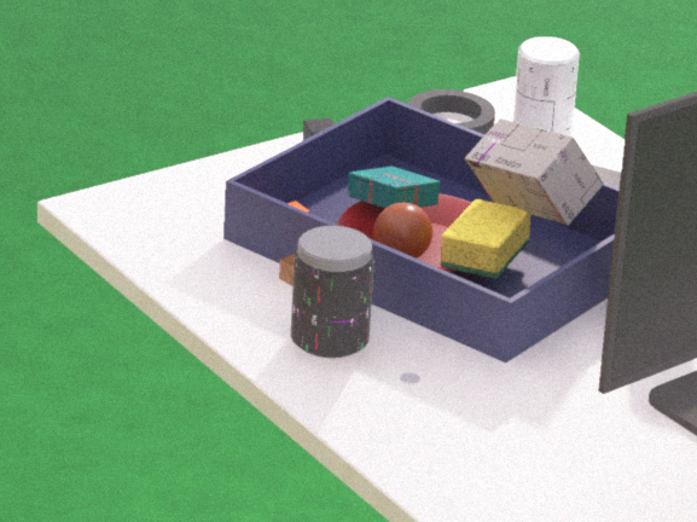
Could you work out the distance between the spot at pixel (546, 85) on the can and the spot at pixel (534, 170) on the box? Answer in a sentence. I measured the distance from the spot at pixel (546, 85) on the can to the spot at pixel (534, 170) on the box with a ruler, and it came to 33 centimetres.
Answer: It comes to 33 centimetres.
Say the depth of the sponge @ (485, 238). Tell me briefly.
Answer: 325 centimetres.
